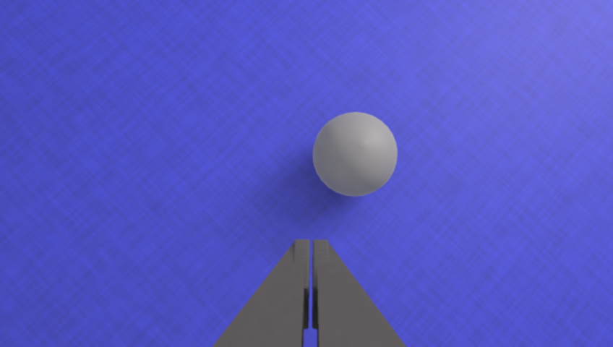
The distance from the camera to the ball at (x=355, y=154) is 237 mm.
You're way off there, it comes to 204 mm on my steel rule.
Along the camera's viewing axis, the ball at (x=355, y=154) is 204 mm out.
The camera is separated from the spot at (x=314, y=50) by 264 mm.
